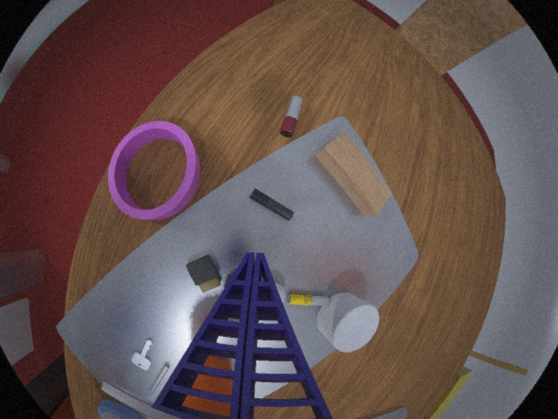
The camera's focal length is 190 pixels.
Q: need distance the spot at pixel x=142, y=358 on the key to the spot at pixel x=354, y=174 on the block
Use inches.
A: 12.5 inches
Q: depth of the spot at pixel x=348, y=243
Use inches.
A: 8.1 inches
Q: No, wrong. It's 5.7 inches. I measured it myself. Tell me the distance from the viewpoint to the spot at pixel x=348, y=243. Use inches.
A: 5.7 inches
